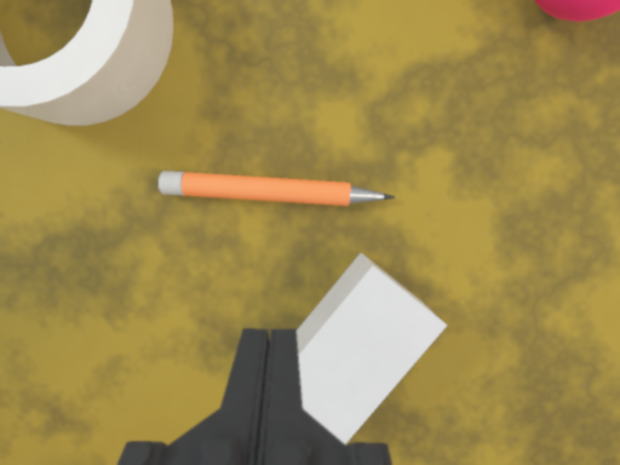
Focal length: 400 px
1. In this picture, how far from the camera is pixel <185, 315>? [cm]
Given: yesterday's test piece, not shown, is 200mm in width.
23 cm
